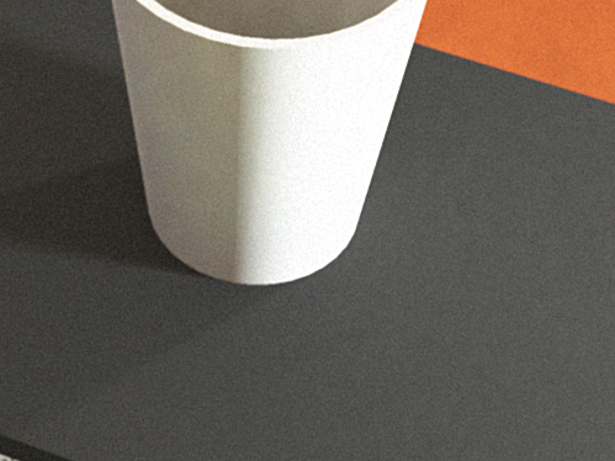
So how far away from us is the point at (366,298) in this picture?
The distance from the camera to the point at (366,298) is 65.6 cm.
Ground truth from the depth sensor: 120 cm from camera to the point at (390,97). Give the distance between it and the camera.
The depth of the point at (390,97) is 120 cm.
